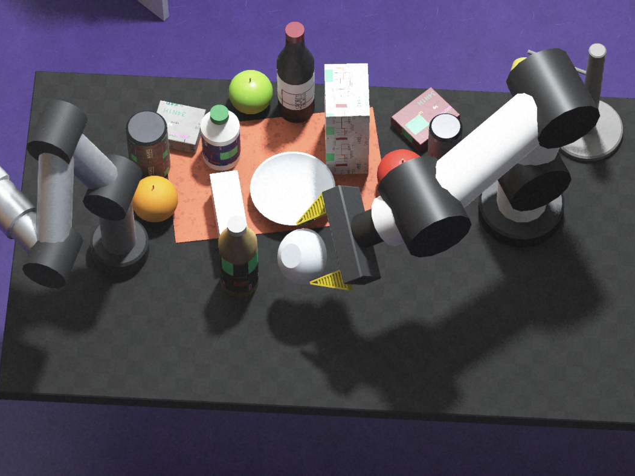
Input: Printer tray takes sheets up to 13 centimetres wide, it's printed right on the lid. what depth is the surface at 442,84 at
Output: Approximately 592 centimetres.
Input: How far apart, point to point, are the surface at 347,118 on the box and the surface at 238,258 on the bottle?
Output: Approximately 29 centimetres.
